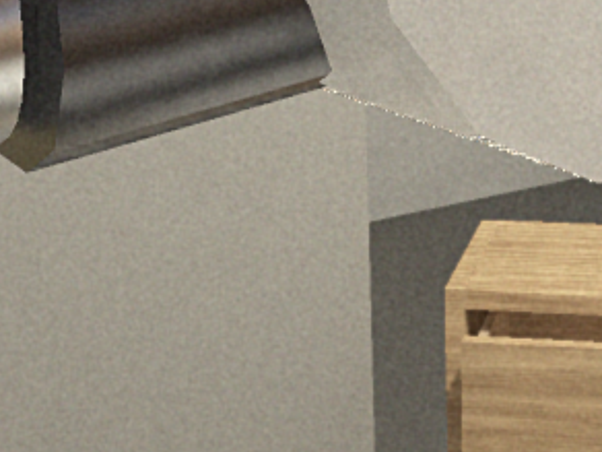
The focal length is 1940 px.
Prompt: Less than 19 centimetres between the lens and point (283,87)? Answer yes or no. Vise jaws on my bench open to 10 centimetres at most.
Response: No

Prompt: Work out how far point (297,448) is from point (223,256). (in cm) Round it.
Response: 19

